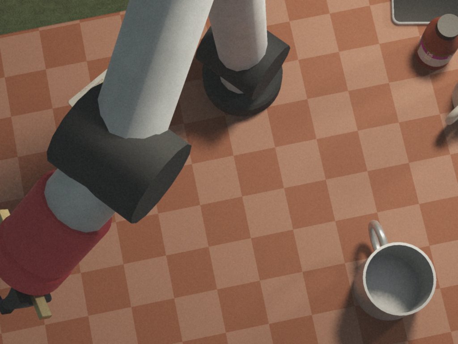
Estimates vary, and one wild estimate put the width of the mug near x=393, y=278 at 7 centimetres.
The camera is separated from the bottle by 122 centimetres.
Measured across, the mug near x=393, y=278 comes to 9 centimetres.
